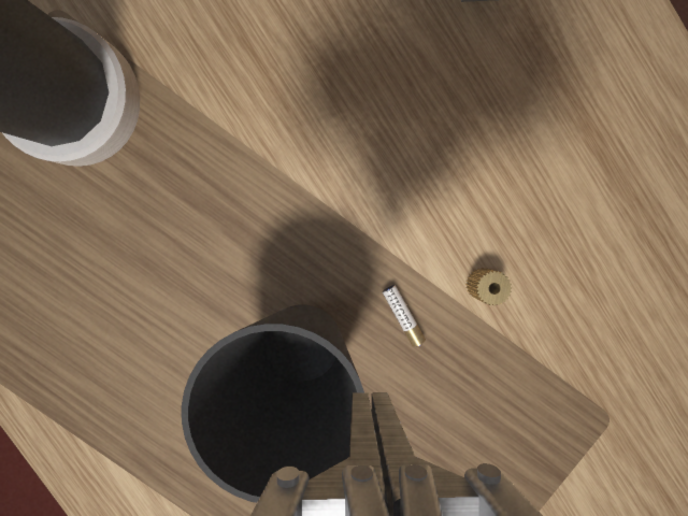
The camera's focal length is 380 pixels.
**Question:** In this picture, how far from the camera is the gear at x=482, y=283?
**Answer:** 243 millimetres.

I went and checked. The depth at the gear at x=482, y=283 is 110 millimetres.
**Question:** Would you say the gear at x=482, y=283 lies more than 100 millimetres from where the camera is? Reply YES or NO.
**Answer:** YES.

